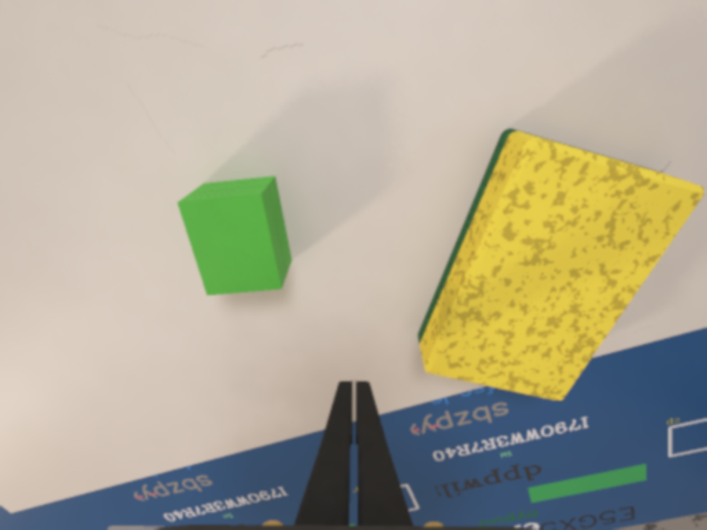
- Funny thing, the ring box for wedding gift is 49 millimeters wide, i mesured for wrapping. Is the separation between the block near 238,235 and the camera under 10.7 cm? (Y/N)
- N.
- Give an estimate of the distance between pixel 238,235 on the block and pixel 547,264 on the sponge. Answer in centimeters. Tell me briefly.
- Close to 10.4 cm.
